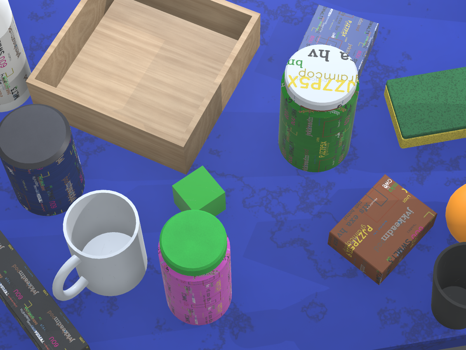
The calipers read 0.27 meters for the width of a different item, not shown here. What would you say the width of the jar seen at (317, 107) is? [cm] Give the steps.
Distance from the camera ≈ 105.7 cm
Endpoints: (280, 106), (355, 110)
Span in pixels = √((355 - 280)² + (110 - 106)²) = 75 px
Focal length ≈ 1060 px
Actual span = distance from the camera · span in pixels / focal length = 105.7 · 75 / 1060 = 7.5 cm
